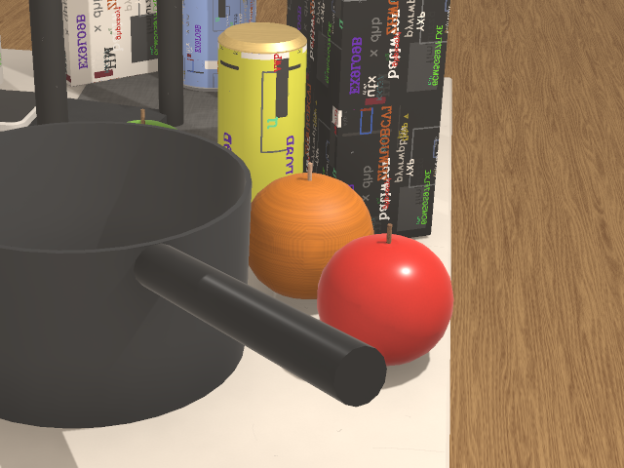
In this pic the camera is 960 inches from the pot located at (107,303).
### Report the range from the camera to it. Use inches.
960 inches can't be right. It looks like about 21.9 inches.

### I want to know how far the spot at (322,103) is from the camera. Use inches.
29.7 inches

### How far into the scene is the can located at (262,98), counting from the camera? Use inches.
28.1 inches

